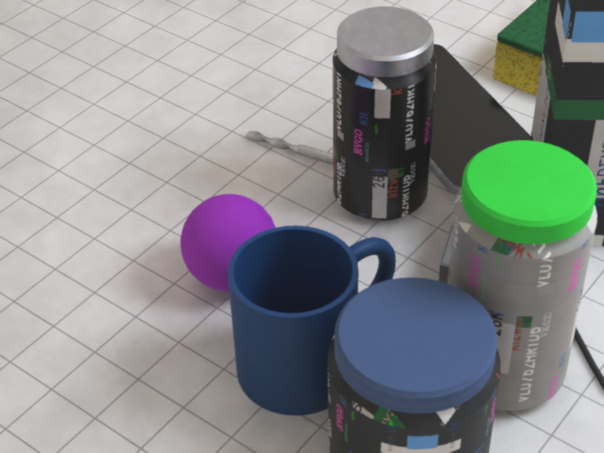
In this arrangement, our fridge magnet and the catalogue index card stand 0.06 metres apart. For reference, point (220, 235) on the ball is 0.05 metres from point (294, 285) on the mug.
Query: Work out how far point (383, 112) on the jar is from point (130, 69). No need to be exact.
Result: 0.26 metres
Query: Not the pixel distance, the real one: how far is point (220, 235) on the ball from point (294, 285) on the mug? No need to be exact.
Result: 0.05 metres
